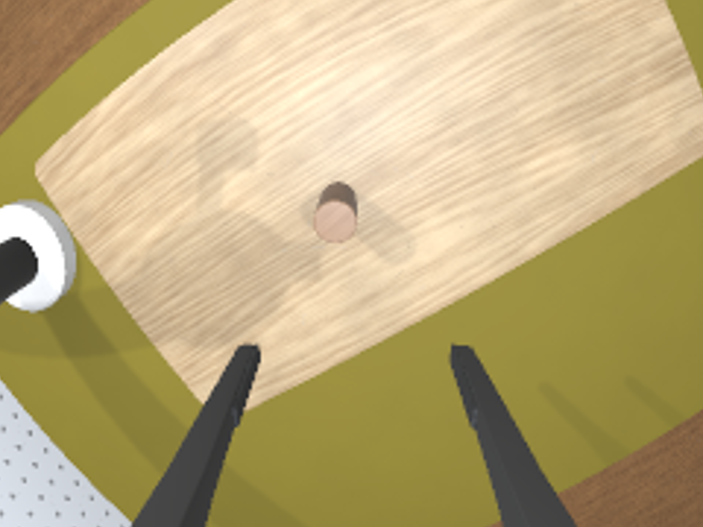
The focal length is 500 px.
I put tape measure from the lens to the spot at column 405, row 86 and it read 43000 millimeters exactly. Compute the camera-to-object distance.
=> I think there's been a mix-up: it looks like 315 millimeters, not 43000 millimeters.
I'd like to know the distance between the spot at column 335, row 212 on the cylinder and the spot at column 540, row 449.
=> 306 millimeters.
